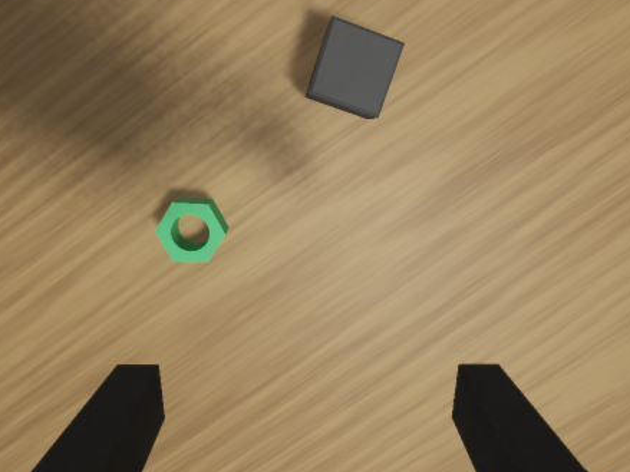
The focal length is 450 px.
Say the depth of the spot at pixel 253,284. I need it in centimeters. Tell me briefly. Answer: Along the camera's viewing axis, the spot at pixel 253,284 is 21.2 centimeters out.
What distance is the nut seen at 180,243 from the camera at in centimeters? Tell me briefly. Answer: The nut seen at 180,243 sits 19.6 centimeters from the camera.
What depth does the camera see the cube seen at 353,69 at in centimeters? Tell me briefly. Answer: The distance from the camera to the cube seen at 353,69 is 16.4 centimeters.
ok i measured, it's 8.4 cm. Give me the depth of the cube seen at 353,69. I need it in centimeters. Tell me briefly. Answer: Seen from the camera, the cube seen at 353,69 lies at a depth of 8.4 centimeters.
